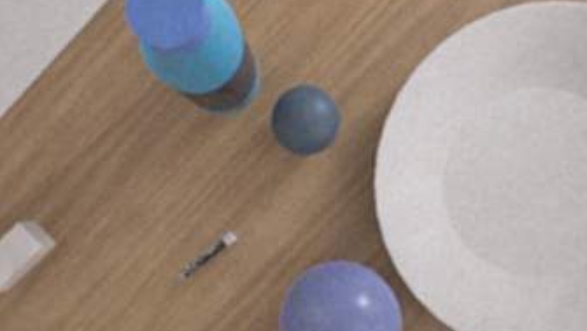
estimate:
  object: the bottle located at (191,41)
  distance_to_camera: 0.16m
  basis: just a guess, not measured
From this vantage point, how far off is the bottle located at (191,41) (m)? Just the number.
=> 0.187
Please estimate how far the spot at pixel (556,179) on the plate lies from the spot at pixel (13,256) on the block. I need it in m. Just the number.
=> 0.329
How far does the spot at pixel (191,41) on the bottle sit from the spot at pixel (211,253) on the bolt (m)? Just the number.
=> 0.139
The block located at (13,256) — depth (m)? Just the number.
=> 0.279
